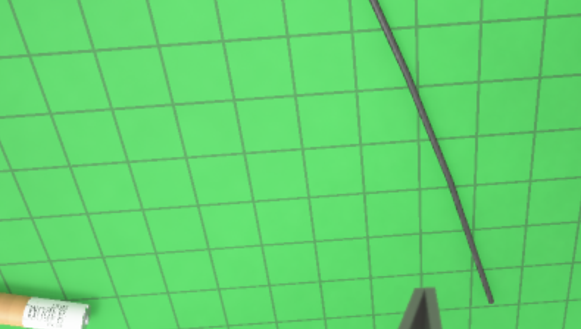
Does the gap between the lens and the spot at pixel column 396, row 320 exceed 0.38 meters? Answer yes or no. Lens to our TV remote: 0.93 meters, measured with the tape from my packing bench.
No
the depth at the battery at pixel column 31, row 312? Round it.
0.31 meters
